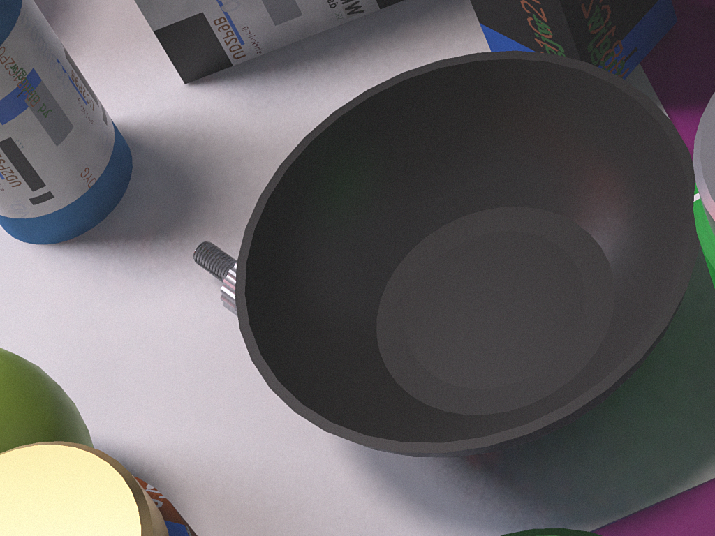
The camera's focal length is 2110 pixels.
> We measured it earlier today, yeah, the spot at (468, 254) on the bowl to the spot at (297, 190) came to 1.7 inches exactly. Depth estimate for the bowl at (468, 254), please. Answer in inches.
The depth is 19.6 inches.
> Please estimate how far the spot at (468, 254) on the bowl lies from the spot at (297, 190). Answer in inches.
Straight line: 1.7 inches.
